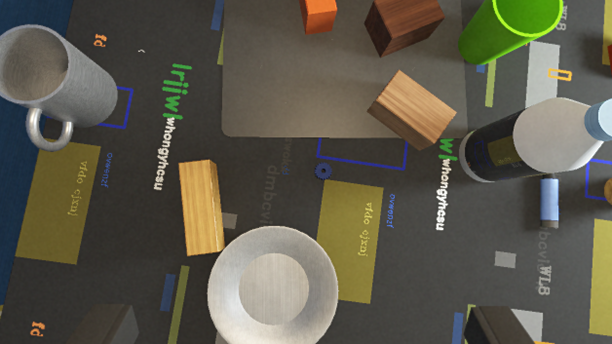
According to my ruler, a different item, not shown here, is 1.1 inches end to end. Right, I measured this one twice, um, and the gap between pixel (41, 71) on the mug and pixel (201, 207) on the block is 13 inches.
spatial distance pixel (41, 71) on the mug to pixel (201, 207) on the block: 13 inches
